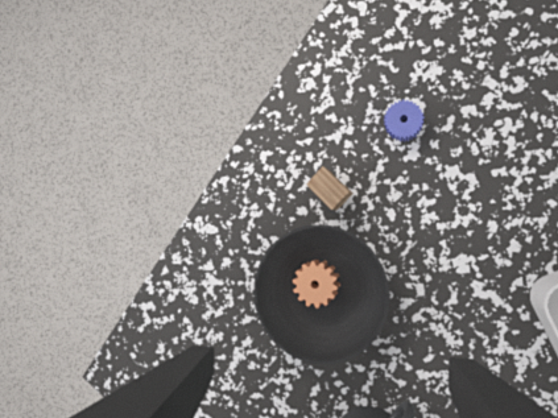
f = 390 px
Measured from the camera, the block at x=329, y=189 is 15 in away.
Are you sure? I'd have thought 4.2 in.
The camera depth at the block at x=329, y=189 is 15 in.
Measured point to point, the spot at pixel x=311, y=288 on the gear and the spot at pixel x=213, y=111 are 42 in apart.
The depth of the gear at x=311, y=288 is 15.7 in.
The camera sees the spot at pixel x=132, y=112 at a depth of 56.9 in.
